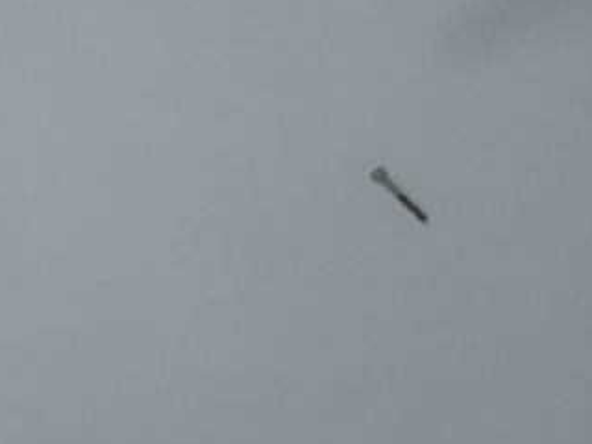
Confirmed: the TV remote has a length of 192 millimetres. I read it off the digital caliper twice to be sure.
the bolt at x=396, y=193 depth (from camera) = 265 millimetres
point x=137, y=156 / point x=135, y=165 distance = 4 millimetres
